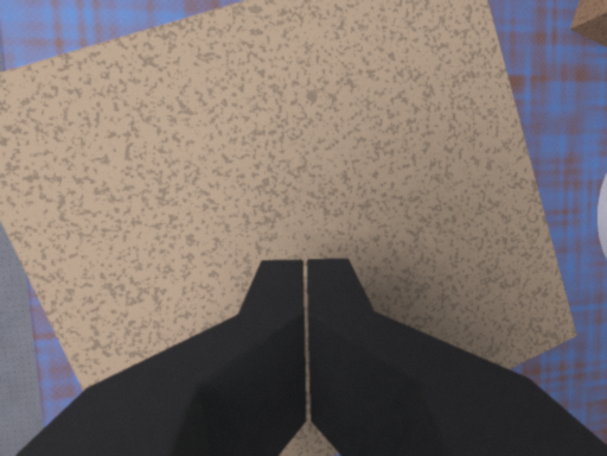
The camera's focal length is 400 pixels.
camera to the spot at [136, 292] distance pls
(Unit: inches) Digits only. 4.4
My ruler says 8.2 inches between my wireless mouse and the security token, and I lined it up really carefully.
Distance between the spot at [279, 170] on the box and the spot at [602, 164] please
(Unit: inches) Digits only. 7.2
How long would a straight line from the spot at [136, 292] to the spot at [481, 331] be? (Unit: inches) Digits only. 4.3
